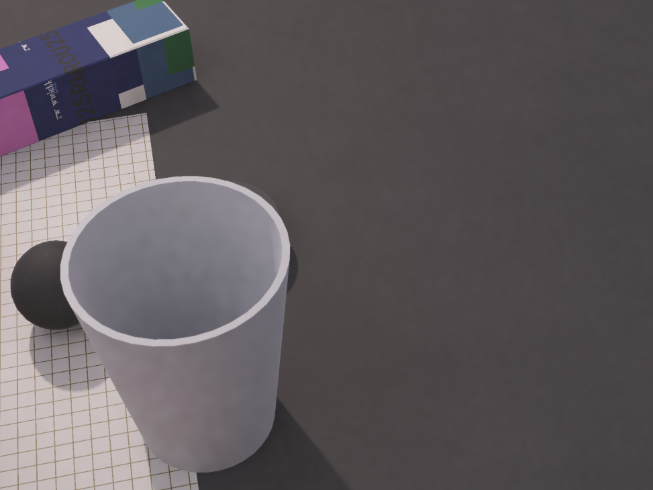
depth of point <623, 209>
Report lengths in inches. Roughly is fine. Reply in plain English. The depth is 22 inches.
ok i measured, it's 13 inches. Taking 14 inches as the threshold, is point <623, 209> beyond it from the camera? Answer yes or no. No.
